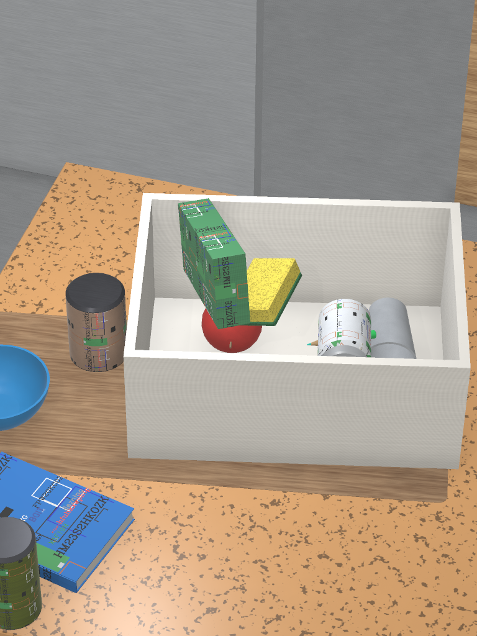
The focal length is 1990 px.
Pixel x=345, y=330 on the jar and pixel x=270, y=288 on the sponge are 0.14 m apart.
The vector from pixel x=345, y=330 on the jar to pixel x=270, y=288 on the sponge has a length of 0.14 m.
